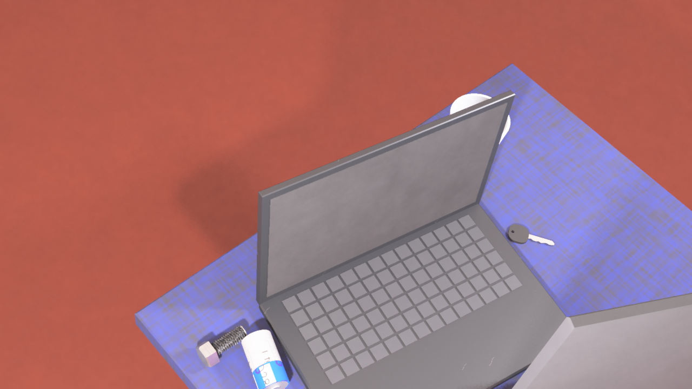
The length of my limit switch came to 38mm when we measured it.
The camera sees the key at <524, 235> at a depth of 1078mm.
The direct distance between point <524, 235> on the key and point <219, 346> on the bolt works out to 404mm.
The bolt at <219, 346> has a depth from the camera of 921mm.
